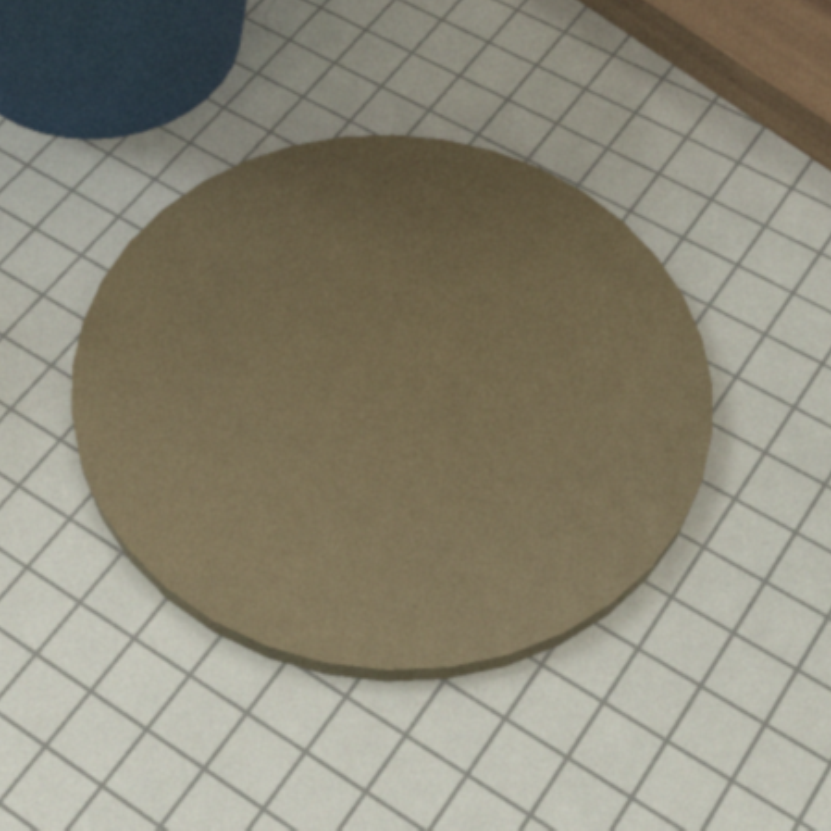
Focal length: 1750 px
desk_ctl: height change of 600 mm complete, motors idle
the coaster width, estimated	96 mm.
